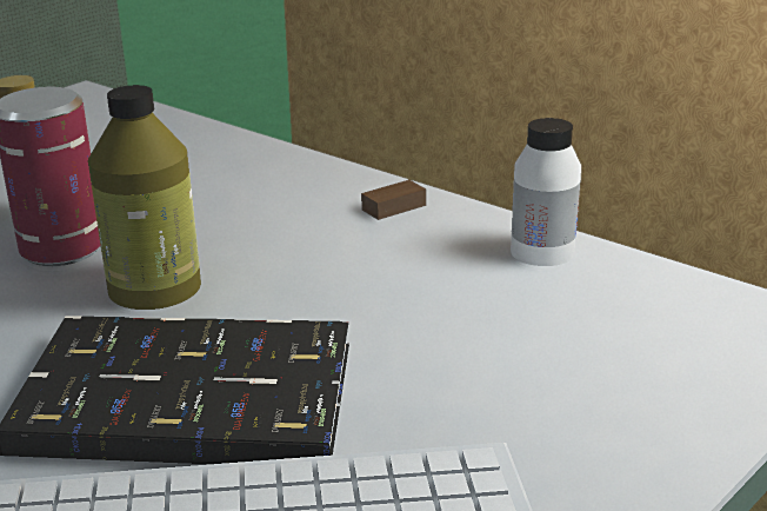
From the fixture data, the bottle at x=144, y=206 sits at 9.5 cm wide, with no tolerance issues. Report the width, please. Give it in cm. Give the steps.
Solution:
Real span ≈ 9.5 cm (given)
So the width is 9.5 cm.
